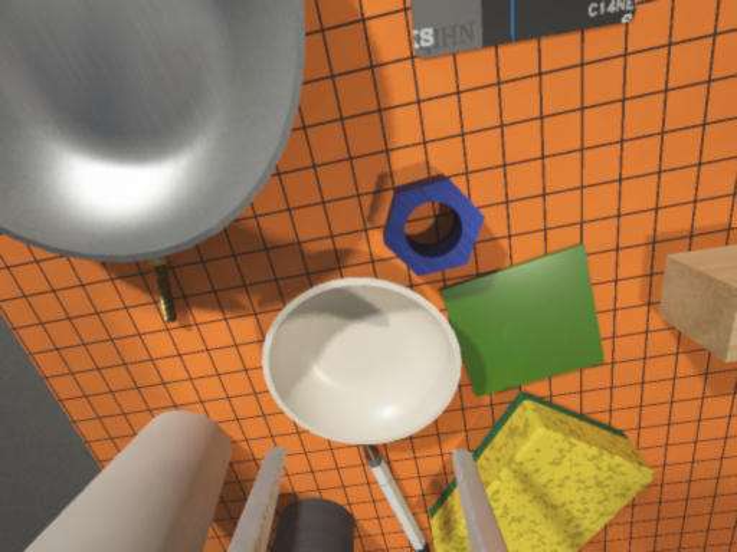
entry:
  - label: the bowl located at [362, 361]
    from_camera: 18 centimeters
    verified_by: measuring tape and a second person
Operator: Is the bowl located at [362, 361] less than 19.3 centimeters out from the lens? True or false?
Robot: True.
